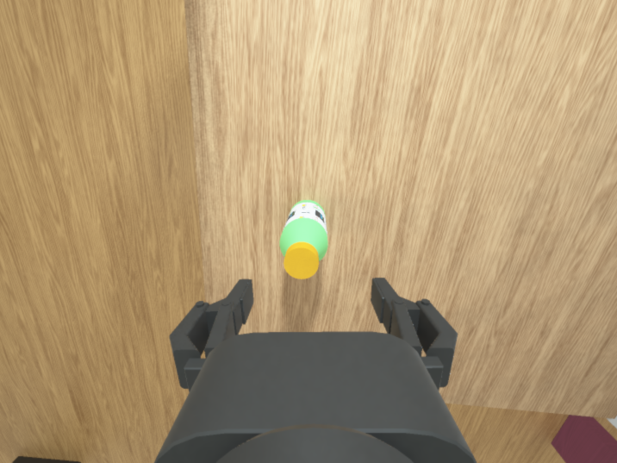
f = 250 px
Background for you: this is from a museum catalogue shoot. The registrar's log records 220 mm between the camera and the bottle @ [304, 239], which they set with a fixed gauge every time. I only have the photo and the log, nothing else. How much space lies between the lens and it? 220 mm
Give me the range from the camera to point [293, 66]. about 274 mm
